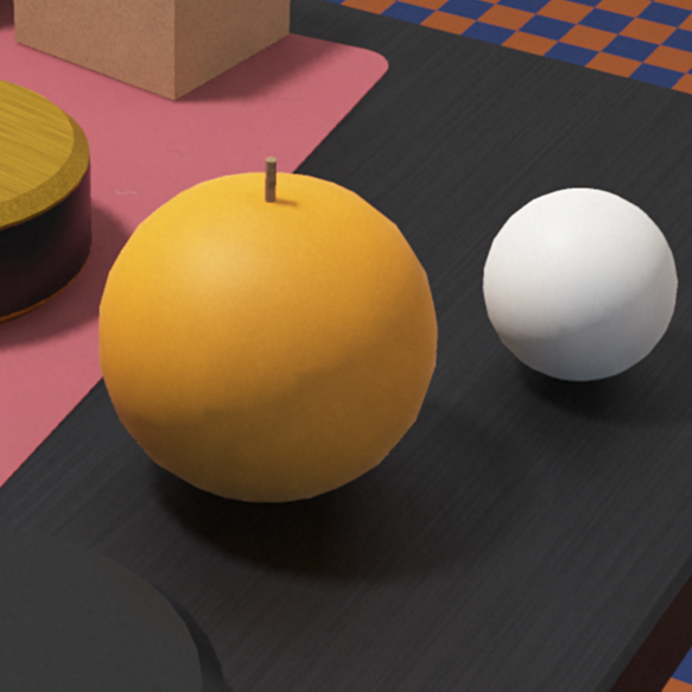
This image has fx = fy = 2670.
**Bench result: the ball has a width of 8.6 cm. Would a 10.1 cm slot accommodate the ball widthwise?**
Yep

